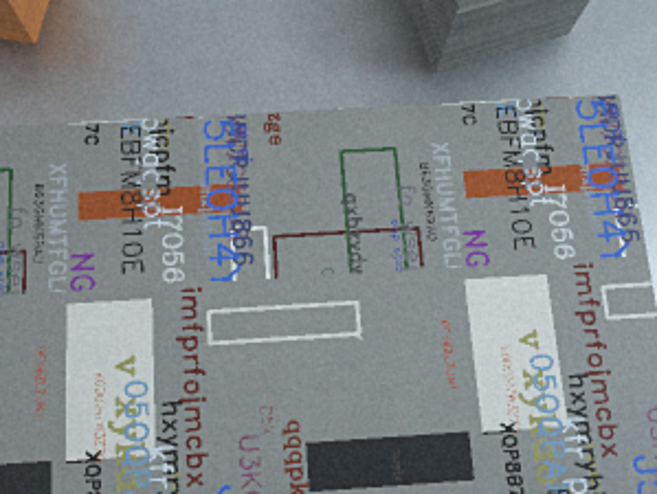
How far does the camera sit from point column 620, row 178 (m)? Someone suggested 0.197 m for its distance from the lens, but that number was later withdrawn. ~0.247 m.
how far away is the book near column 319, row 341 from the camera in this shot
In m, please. ~0.227 m.
